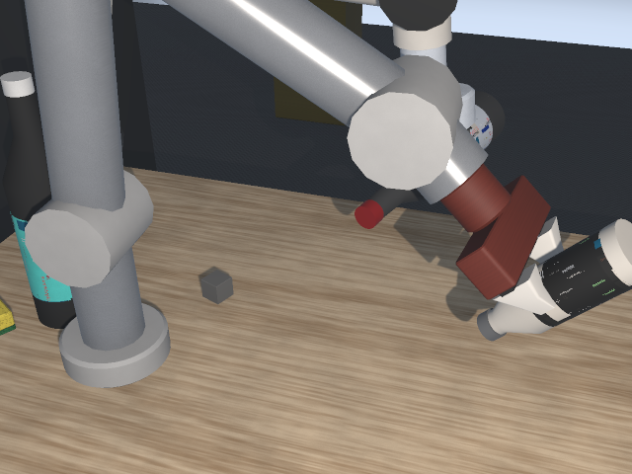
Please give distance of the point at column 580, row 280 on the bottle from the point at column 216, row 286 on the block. 46.2 centimetres
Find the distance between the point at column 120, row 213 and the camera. 75.3 centimetres
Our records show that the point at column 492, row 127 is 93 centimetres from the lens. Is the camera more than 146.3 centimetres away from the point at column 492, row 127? no
